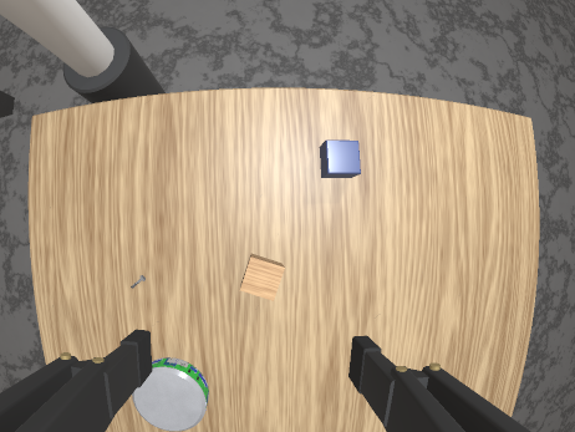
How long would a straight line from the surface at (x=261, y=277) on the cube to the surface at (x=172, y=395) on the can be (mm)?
162 millimeters
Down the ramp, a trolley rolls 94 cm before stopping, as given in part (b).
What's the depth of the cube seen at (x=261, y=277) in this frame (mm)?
315 millimeters
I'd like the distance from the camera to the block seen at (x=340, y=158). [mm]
325 millimeters
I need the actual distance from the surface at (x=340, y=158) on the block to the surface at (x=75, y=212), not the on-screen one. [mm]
297 millimeters
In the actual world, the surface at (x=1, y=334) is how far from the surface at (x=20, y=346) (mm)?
122 millimeters
